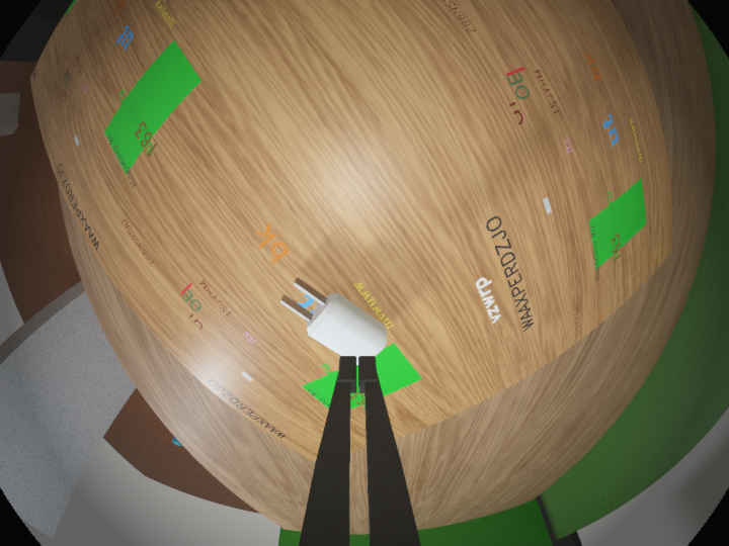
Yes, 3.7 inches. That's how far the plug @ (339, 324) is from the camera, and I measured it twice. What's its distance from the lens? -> 3.7 inches
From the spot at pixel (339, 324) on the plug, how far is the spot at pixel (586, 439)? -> 15.2 inches
